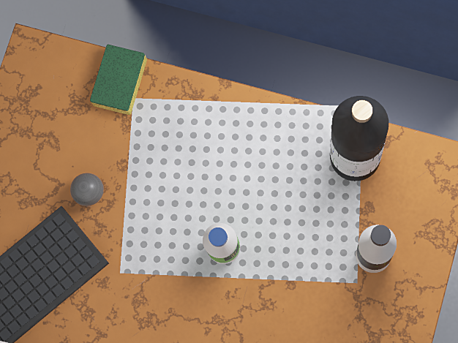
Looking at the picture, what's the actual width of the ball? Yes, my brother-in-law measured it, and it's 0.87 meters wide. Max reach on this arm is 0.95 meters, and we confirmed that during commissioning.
That 0.87 meters doesn't fit this picture. I'd estimate 0.05 meters.
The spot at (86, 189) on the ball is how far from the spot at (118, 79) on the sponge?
Just about 0.21 meters.
